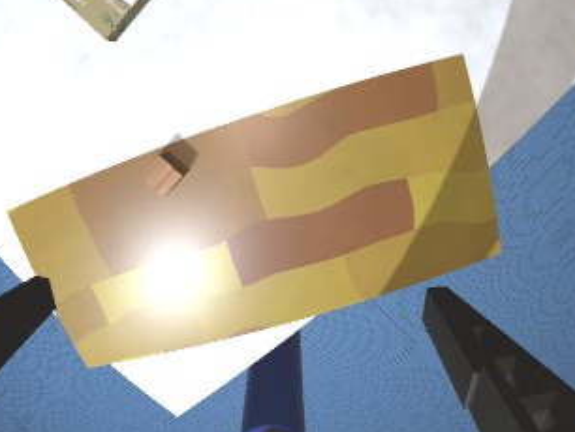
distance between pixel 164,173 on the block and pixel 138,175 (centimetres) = 5
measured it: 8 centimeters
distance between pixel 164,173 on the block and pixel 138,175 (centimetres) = 8
